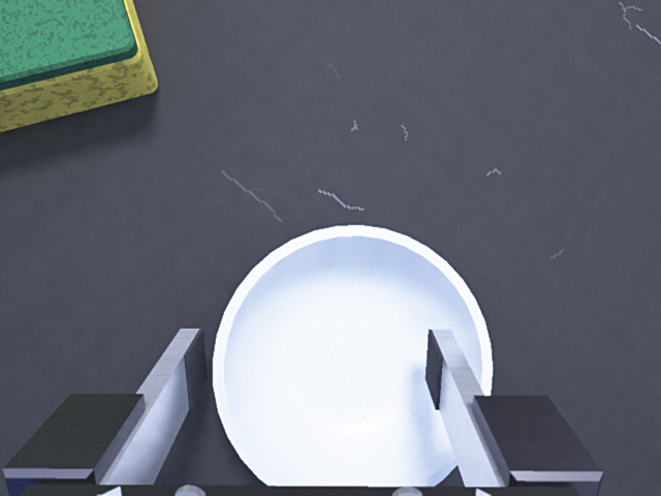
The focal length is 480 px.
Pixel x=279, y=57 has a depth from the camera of 17 centimetres.
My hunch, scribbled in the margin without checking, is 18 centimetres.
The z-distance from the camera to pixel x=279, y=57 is 17 centimetres.
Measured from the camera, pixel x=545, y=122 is 18 centimetres away.
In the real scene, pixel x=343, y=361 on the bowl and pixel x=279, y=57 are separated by 11 centimetres, point to point.
